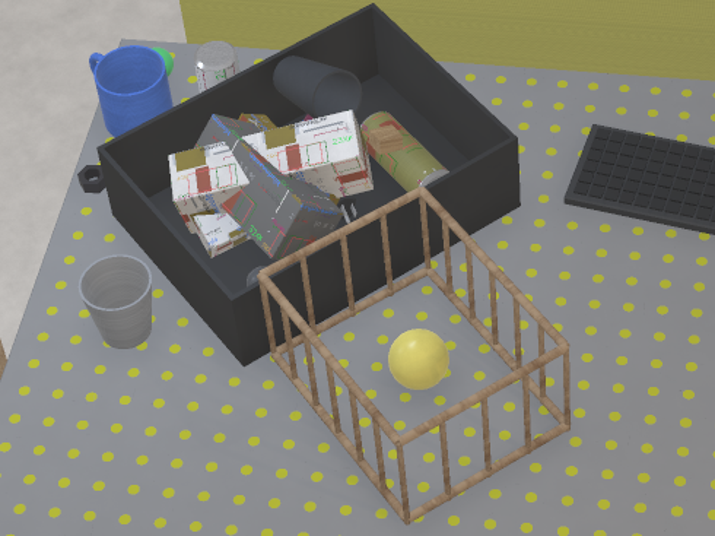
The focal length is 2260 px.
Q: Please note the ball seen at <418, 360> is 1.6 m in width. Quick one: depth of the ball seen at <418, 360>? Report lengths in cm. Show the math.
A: 1.6 m can't be right, so I'll go by the picture.
Physical size ≈ 6.7 cm
Edge pixels: (388, 359), (448, 359)
Apparent size = 448 - 388 = 60 px
Distance from the camera = focal length × physical size / apparent size = 2260 × 6.7 / 60 = 252.4 cm
